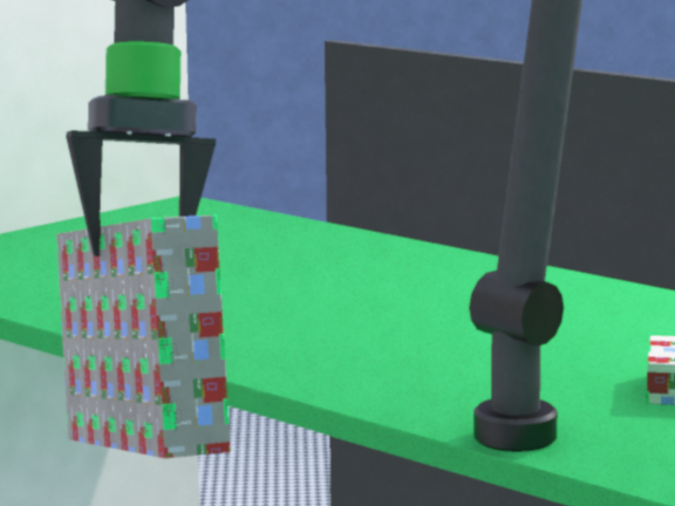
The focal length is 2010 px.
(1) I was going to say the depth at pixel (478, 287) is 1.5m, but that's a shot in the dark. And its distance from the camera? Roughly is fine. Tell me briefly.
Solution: Roughly 2.1m.
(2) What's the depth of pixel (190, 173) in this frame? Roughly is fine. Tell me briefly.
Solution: The depth is 1.7m.
